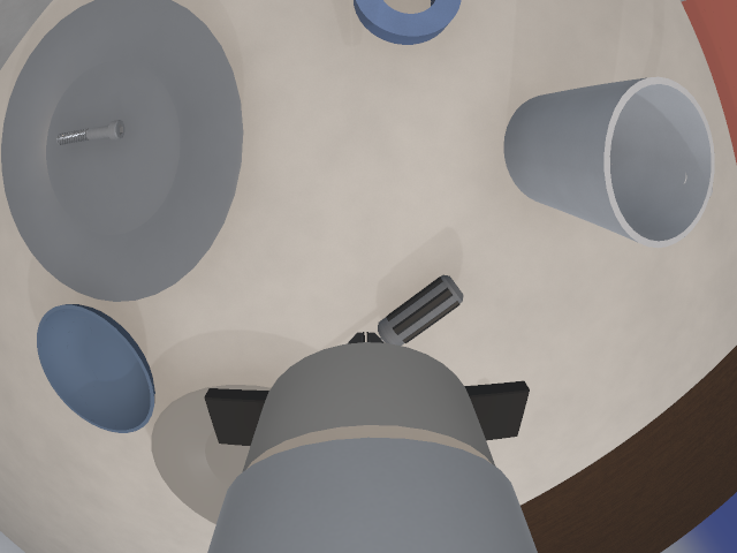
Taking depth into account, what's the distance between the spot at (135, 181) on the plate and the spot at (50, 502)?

49.8 cm.

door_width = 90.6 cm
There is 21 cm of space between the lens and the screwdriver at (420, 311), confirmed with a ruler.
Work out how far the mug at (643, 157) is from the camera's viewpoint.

15.6 cm.

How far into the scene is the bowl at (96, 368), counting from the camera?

23.5 cm.

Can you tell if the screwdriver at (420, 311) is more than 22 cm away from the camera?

No.

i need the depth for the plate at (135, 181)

19.2 cm.

